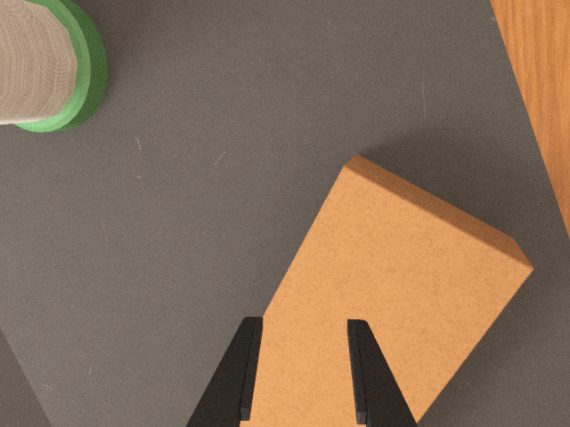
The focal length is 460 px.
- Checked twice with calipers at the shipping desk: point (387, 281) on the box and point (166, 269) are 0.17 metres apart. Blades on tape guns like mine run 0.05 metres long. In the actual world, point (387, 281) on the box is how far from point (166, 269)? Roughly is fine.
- 0.17 metres
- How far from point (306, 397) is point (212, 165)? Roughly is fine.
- 0.16 metres
